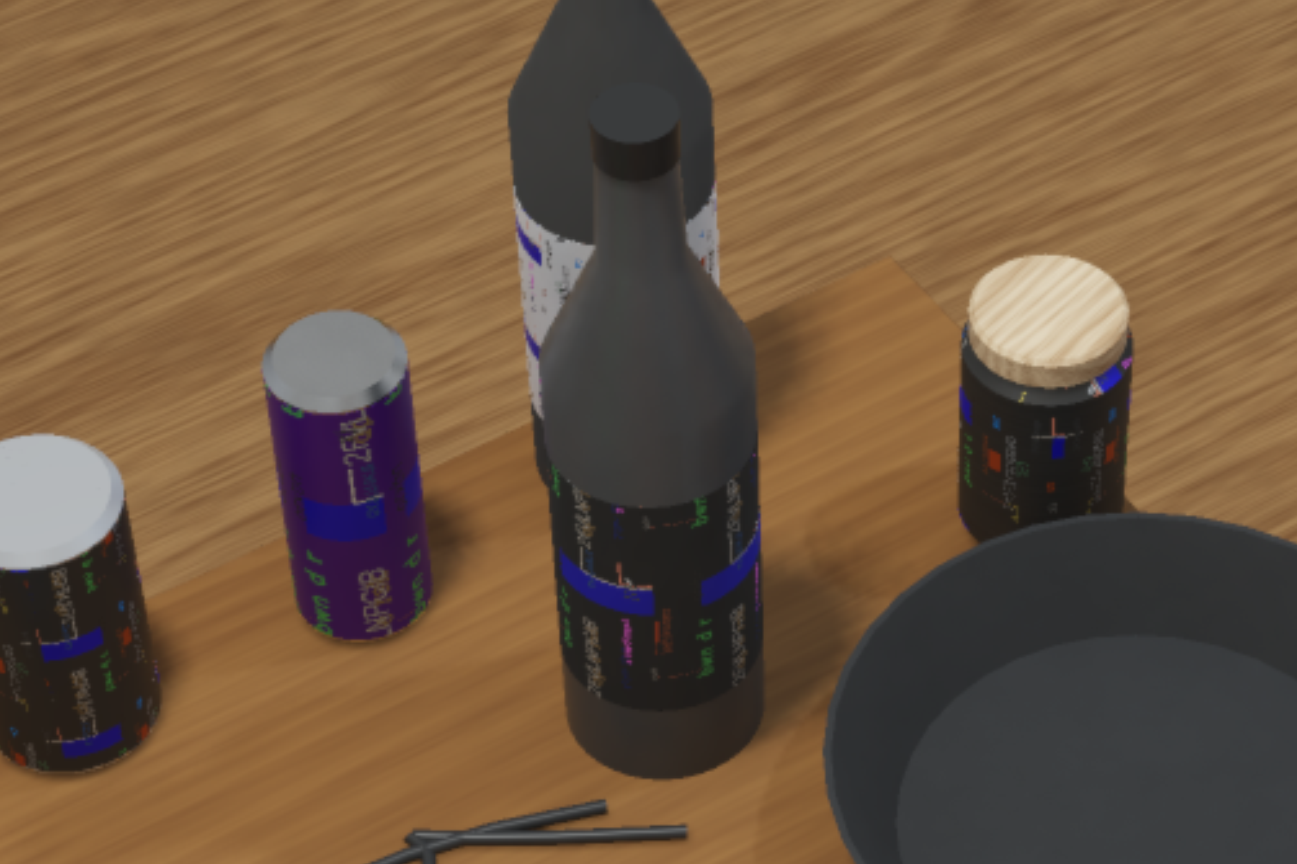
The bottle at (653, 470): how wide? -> Approximately 0.07 metres.
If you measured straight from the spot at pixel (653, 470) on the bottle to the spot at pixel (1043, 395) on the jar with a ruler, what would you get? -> Approximately 0.19 metres.
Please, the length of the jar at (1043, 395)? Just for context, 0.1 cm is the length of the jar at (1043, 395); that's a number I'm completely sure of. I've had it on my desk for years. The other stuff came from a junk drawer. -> 0.1 cm can't be right. It looks like about 0.1 metres.
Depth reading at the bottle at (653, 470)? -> Approximately 1.51 metres.
